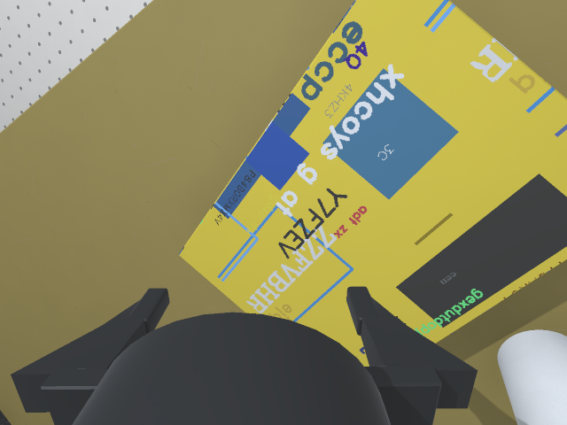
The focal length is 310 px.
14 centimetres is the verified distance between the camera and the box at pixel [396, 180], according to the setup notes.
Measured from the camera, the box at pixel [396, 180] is 14 centimetres away.
